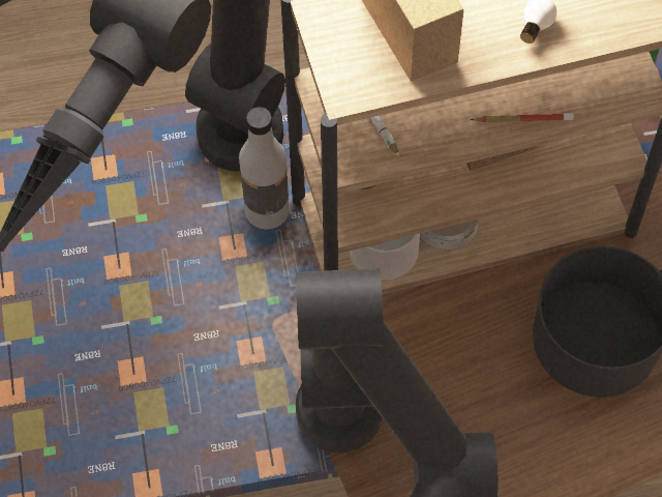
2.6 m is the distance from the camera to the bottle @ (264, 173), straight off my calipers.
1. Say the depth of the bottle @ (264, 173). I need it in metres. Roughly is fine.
2.6 m, going by the figure you gave.
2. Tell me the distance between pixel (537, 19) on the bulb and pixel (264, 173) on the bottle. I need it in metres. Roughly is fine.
0.6 m
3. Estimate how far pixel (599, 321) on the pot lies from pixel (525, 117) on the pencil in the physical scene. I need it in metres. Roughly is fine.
Straight line: 0.5 m.
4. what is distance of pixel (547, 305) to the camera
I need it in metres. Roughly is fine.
2.7 m.
